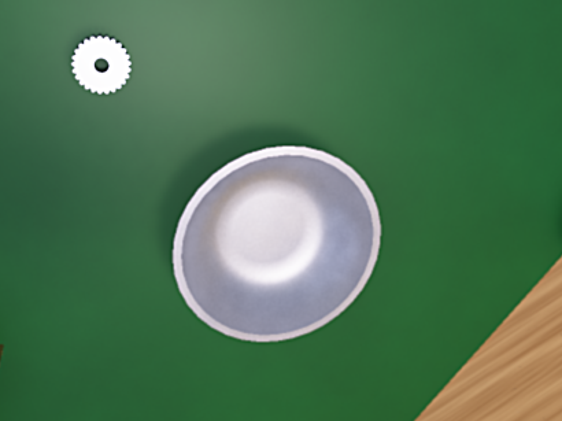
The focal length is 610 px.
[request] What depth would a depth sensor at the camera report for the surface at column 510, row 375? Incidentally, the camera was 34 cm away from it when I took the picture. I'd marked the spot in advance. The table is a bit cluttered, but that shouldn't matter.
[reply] 34 cm.
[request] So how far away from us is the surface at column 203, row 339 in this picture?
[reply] ~27.8 cm.
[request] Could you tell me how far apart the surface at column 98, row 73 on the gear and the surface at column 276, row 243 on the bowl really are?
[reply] ~10.4 cm.
